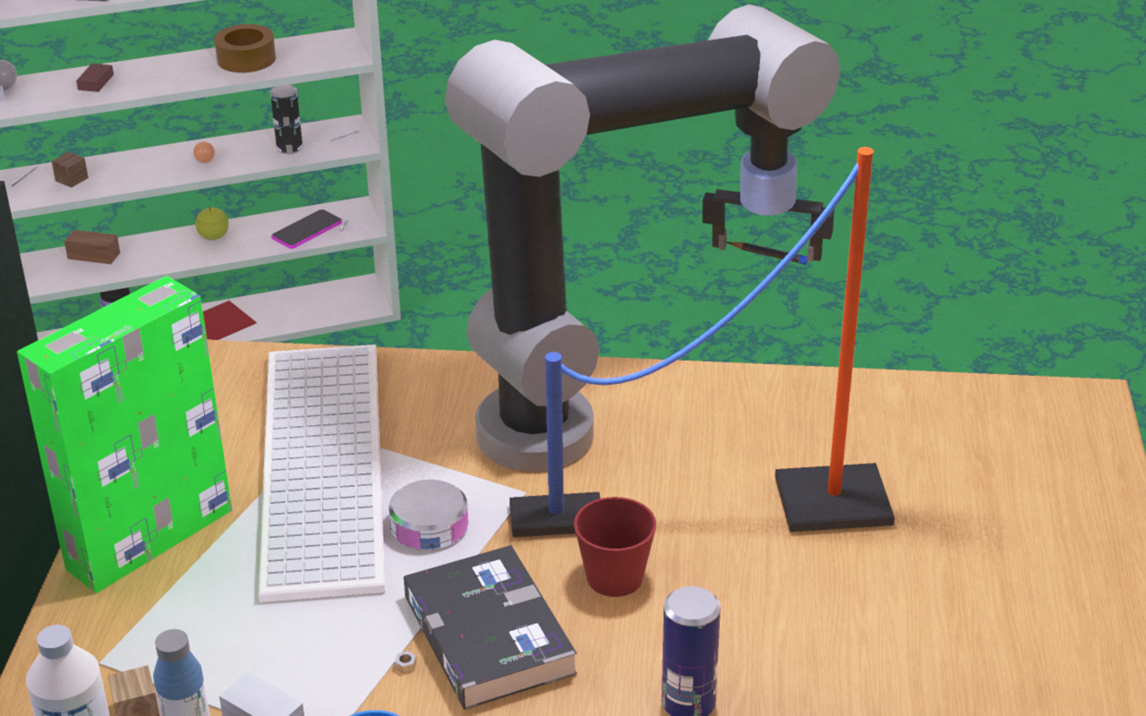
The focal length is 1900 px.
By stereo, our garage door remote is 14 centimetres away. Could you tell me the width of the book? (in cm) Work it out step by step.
Depth ≈ 189.6 cm
Opposite edges: (434, 653), (542, 597)
Size in the image = √((542 − 434)² + (653 − 597)²) = 122 px
True size = depth × size in the image / focal length = 189.6 × 122 / 1900 = 12.2 cm
